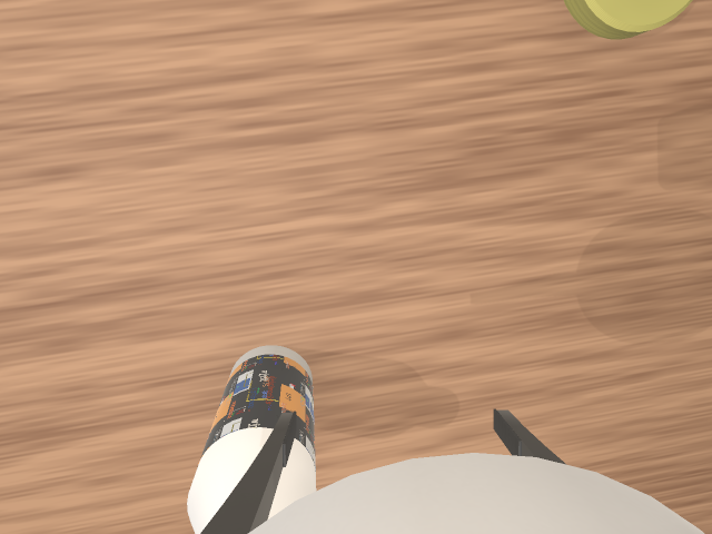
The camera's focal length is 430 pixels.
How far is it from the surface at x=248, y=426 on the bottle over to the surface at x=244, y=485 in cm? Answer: 12 cm.
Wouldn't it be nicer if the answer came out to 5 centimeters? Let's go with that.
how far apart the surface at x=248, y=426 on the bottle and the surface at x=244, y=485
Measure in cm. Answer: 12 cm.
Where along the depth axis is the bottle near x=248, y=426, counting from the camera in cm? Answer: 21.3 cm.
